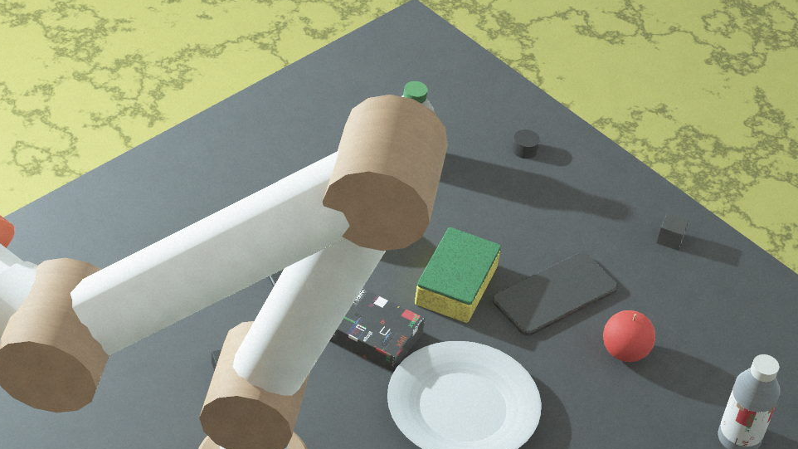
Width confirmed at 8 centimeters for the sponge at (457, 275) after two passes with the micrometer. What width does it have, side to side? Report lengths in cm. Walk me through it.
True span = 8.0 cm, as given
No estimate is needed, so the answer is 8.0 cm.
